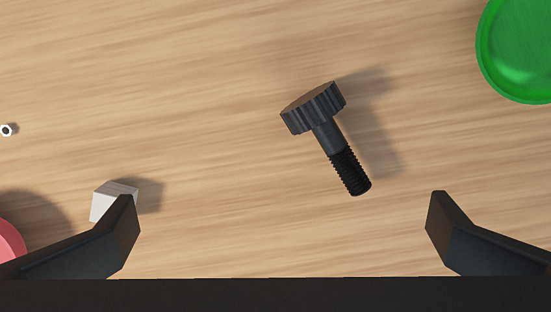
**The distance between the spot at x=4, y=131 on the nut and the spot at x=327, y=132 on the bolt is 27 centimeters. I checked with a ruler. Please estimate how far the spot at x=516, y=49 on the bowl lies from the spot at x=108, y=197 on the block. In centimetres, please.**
34

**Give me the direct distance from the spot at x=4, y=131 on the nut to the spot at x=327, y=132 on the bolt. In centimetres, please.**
27

